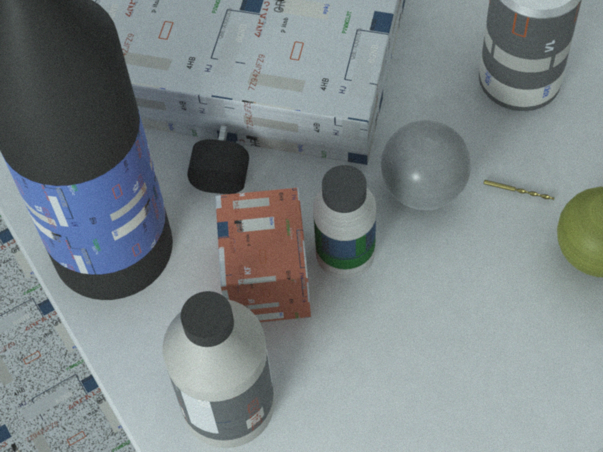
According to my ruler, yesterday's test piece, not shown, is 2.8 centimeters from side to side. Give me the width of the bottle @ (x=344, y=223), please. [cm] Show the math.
Depth ≈ 80.3 cm
Endpoints: (314, 222), (375, 222)
Size in the image = 375 - 314 = 61 px
Focal length ≈ 1170 px
Physical size = depth * size in the image / focal length = 80.3 * 61 / 1170 = 4.2 cm
